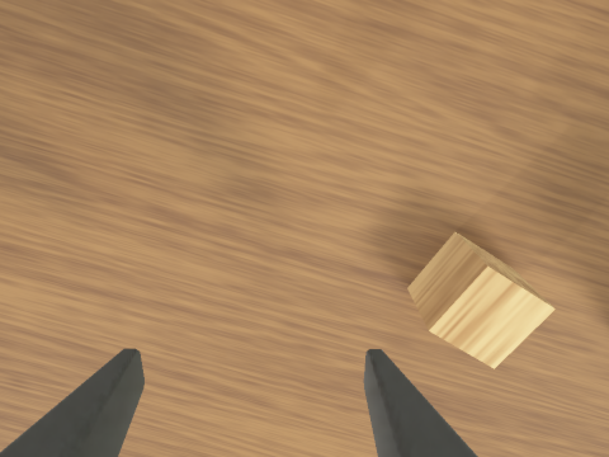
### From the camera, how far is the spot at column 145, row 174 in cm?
14.3 cm

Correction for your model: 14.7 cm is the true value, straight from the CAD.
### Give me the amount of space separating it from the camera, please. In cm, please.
14.7 cm

